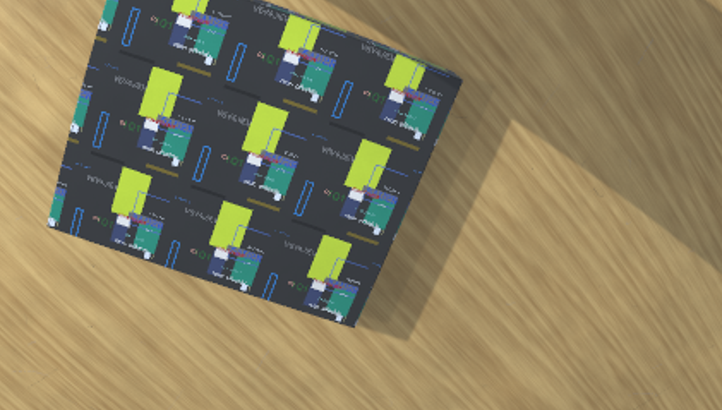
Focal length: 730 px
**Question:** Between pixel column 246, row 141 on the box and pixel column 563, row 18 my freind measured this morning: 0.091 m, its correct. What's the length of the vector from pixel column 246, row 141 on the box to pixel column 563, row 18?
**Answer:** 0.091 m.

